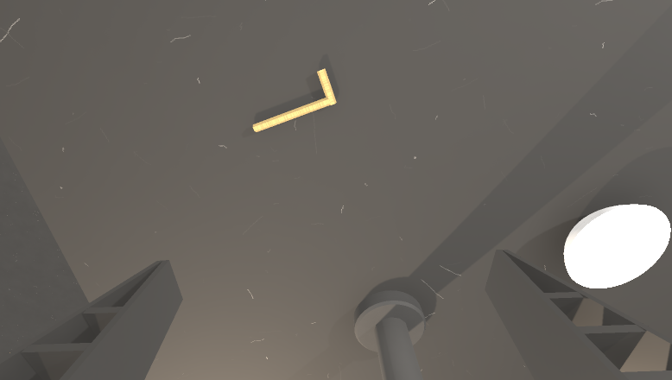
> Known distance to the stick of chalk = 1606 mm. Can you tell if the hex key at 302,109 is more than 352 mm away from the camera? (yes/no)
no
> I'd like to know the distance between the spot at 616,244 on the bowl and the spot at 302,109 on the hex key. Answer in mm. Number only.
391
